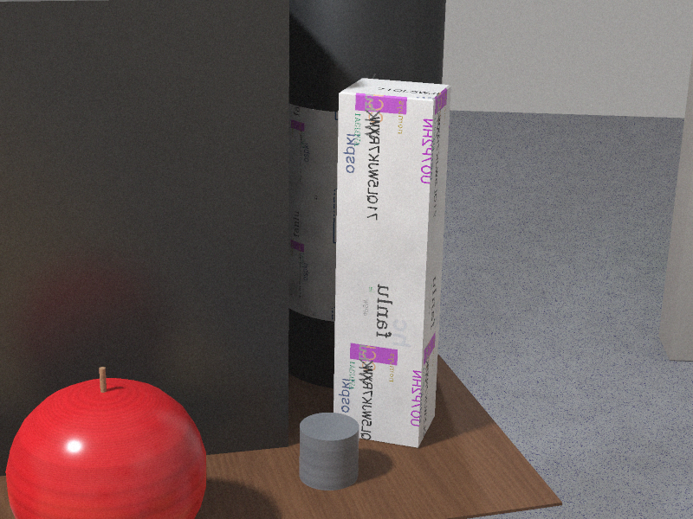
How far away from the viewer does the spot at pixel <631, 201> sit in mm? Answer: 3911
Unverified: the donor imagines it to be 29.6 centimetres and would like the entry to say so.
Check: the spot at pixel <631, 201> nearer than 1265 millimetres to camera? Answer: No.
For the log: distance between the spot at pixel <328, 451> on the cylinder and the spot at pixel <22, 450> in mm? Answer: 143
